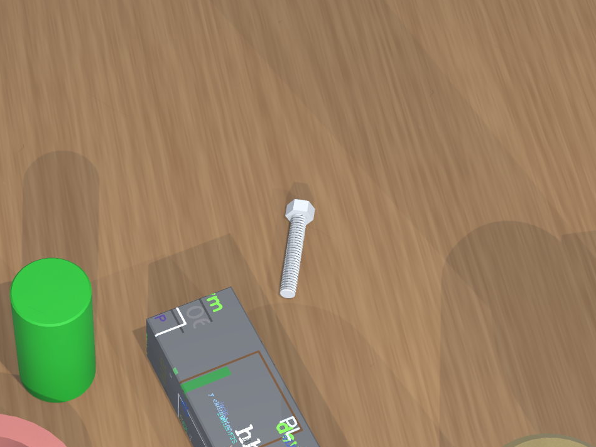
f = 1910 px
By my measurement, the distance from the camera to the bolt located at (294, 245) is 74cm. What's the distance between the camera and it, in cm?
74cm
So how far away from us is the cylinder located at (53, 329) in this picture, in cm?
66cm
